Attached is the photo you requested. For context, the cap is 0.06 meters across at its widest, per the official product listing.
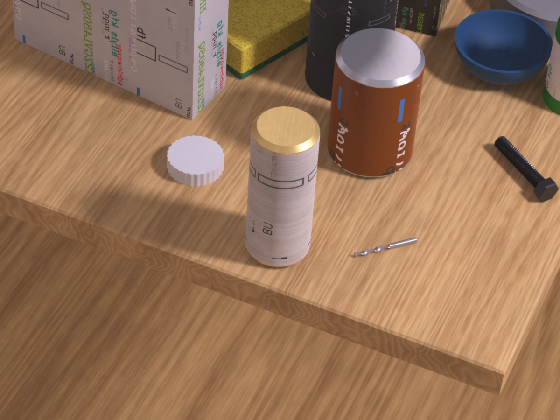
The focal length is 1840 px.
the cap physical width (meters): 0.06
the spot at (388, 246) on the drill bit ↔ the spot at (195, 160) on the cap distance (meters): 0.23
